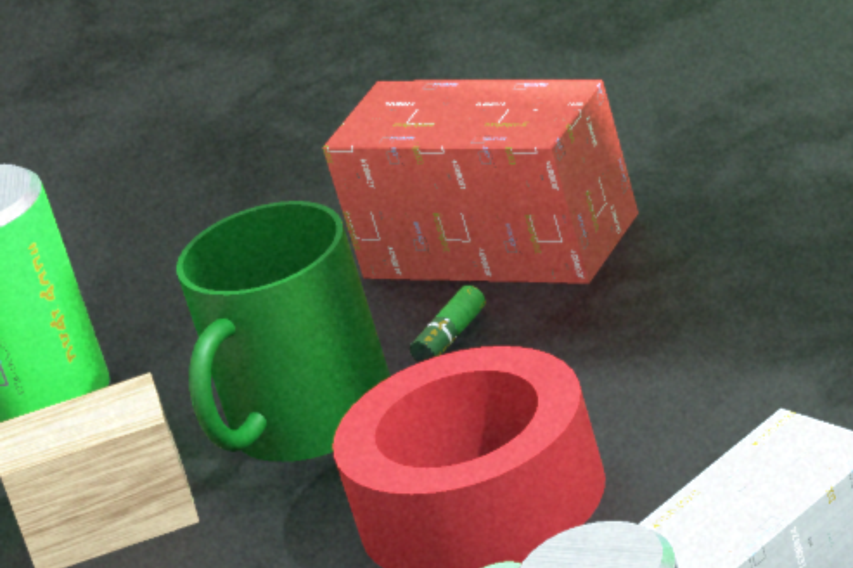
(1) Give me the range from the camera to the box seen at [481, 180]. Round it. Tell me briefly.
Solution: 199 centimetres from the camera.
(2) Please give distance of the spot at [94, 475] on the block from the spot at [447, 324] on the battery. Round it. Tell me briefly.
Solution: Just about 20 centimetres.
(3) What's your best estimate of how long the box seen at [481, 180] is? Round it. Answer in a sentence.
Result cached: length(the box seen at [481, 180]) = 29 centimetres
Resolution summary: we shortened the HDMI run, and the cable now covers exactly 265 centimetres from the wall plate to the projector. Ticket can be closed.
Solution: The stated value is 29 centimetres.
